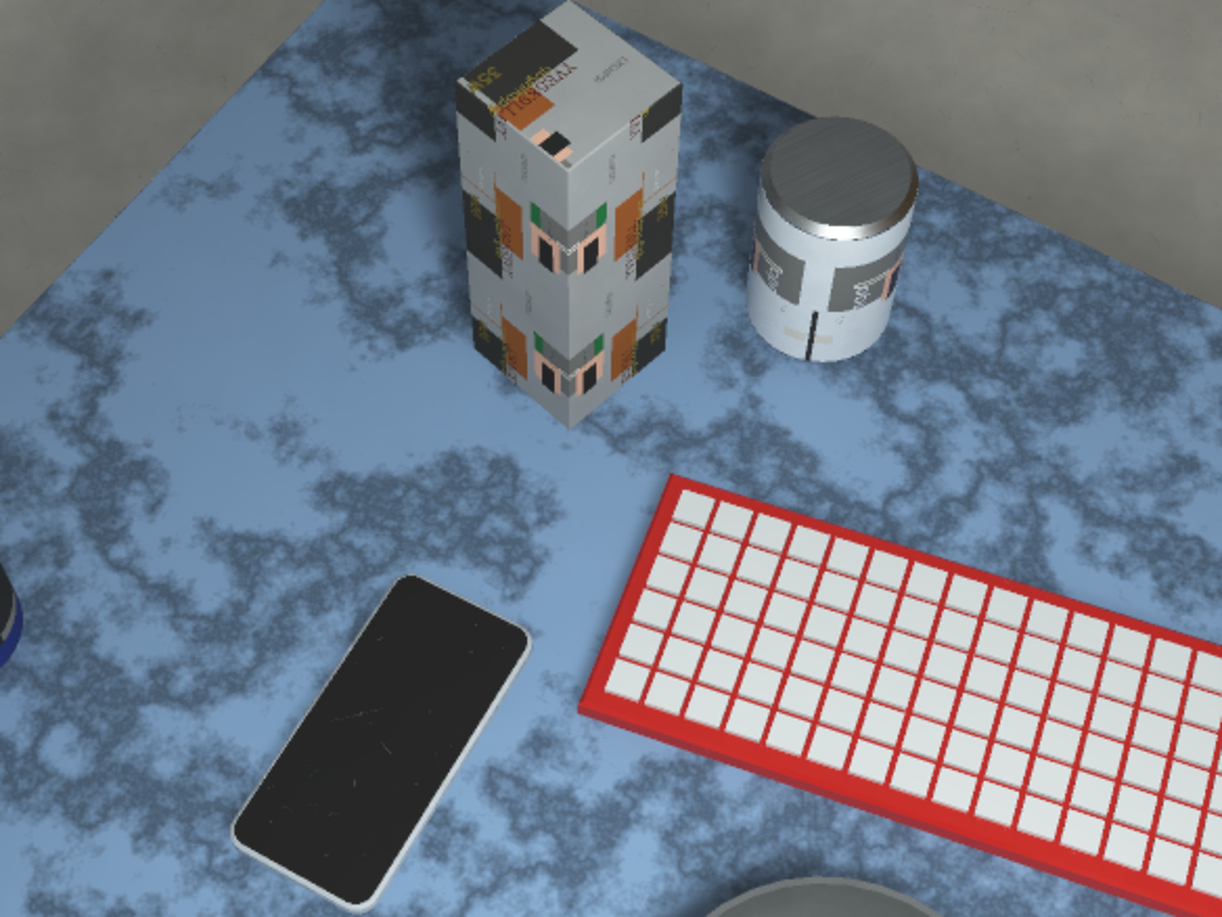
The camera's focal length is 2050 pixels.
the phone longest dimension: 0.15m
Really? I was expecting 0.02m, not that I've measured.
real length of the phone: 0.15m
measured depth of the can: 0.95m
